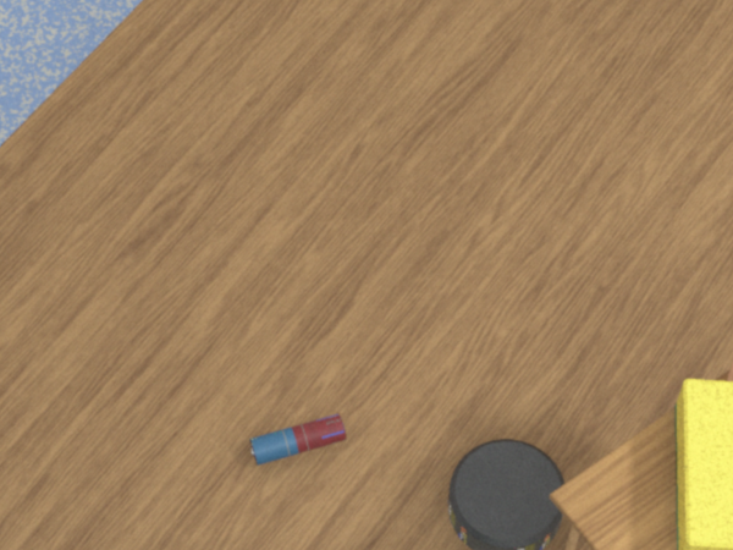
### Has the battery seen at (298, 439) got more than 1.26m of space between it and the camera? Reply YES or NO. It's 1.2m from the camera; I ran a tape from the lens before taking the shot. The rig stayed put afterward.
NO

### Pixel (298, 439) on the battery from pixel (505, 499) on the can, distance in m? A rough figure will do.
0.15

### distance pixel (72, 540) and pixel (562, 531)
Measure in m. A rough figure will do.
0.33

